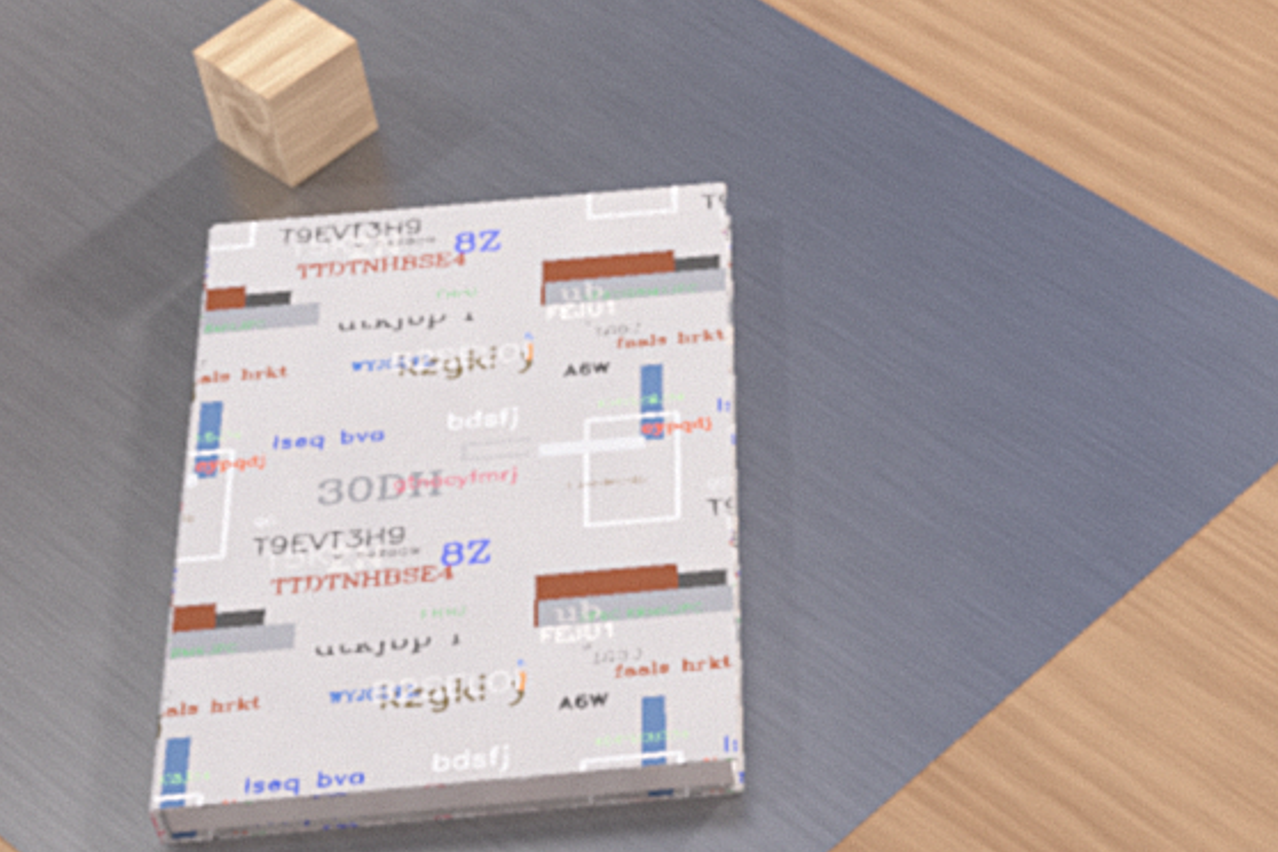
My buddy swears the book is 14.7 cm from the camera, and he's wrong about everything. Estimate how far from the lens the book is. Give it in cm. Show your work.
True size ≈ 12.6 cm
Edges: (178, 520), (737, 505)
Size in the image = sqrt((737 - 178)^2 + (520 - 505)^2) = 559 px
Focal length ≈ 3790 px
Distance = focal length * true size / size in the image = 3790 * 12.6 / 559 = 85.4 cm
